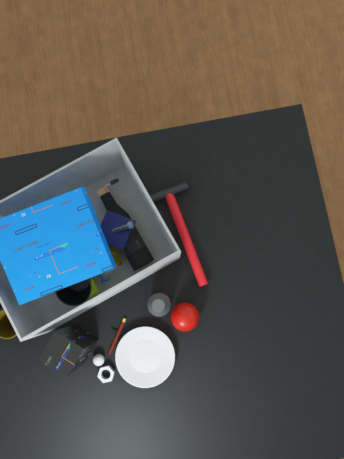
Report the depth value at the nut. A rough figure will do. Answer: About 47 in.
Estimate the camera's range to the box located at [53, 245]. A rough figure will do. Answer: About 40 in.
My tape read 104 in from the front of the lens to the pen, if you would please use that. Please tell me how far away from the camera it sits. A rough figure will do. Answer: 104 in.
